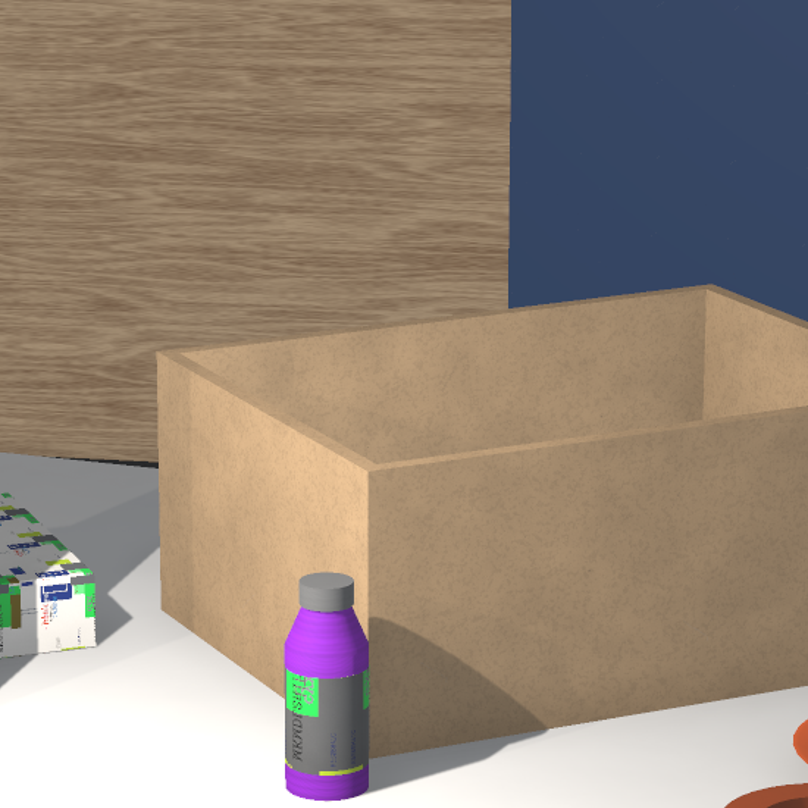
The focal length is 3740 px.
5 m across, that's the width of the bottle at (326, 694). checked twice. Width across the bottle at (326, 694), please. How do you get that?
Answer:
5 m can't be right, so I'll go by the picture.
Depth: about 205.0 cm
Edge pixels: (285, 686), (368, 686)
Size in pixels = 368 - 285 = 83 px
True size = depth * size in pixels / focal length = 205.0 * 83 / 3740 = 4.5 cm
